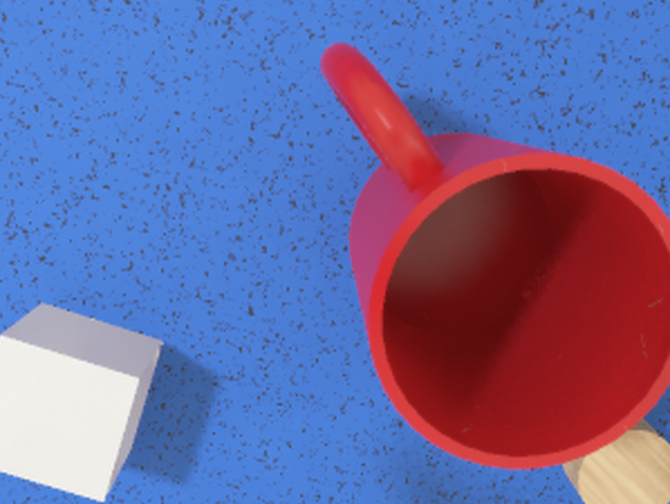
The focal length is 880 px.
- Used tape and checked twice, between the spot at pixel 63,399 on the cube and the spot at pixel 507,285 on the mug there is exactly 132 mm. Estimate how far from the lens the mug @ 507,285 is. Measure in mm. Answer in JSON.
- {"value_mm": 266}
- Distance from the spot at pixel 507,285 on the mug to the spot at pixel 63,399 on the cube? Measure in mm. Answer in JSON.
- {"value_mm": 132}
